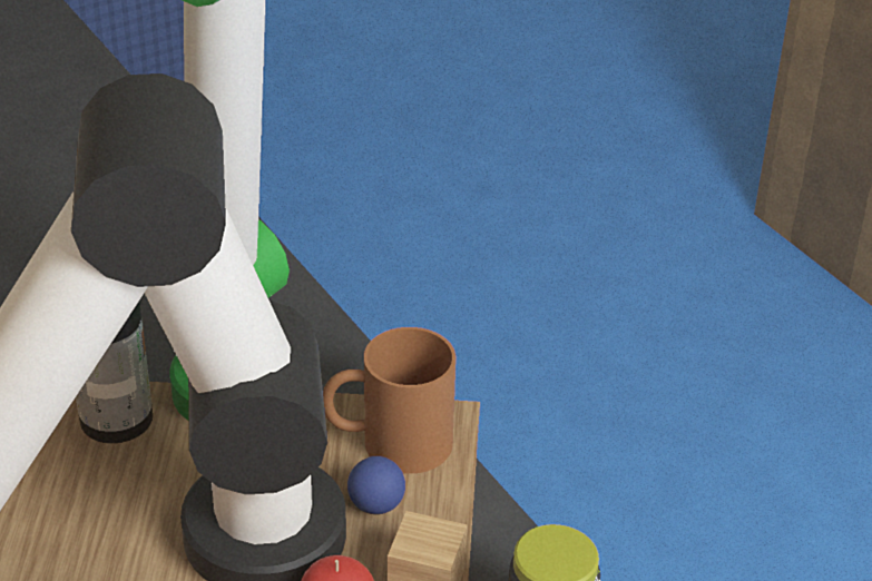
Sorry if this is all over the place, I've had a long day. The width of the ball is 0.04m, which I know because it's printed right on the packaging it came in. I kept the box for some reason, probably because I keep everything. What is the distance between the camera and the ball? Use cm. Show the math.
Actual size ≈ 4.0 cm (given)
Opposite edges: (348, 485), (404, 485)
Size in pixels = 404 - 348 = 56 px
Focal length ≈ 1720 px
Distance from the camera = focal length · actual size / size in pixels = 1720 · 4.0 / 56 = 122.9 cm
